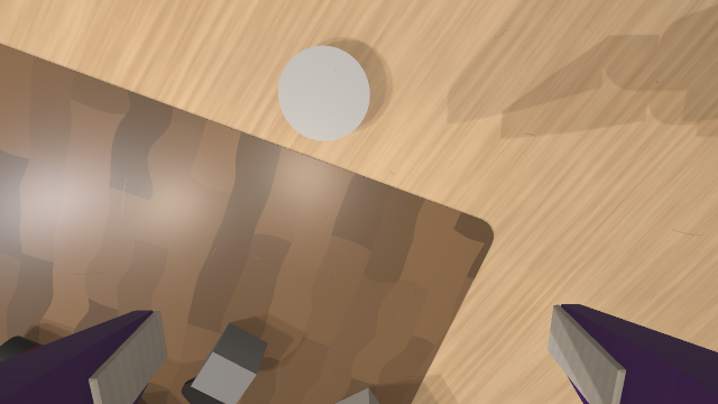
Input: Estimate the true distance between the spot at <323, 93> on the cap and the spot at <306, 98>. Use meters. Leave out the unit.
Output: 0.009
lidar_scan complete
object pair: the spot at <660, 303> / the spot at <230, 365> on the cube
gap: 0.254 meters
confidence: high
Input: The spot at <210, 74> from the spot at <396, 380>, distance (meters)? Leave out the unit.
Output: 0.211
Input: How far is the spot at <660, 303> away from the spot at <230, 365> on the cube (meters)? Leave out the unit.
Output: 0.254
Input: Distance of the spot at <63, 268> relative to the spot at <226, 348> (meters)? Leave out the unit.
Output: 0.107
